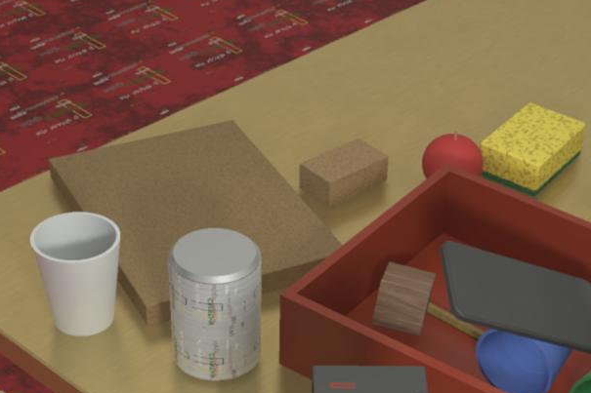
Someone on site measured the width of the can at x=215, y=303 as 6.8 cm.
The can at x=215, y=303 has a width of 6.8 cm.
